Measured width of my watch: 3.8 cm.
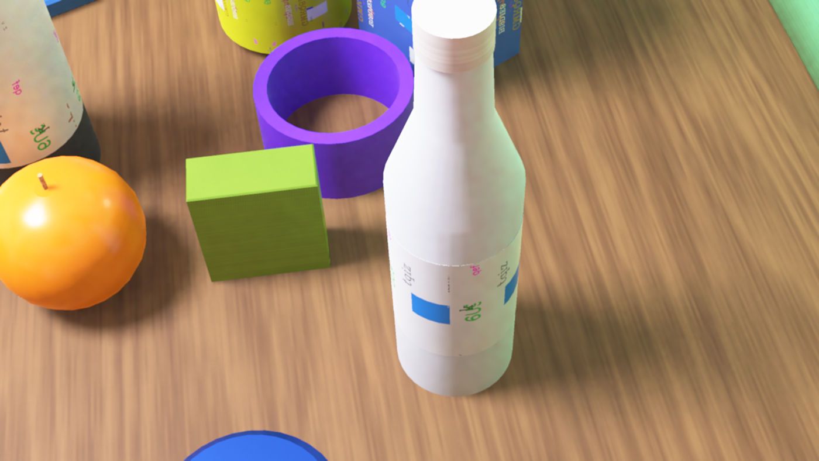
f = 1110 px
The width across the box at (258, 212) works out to 7 cm.
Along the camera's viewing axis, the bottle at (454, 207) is 44 cm out.
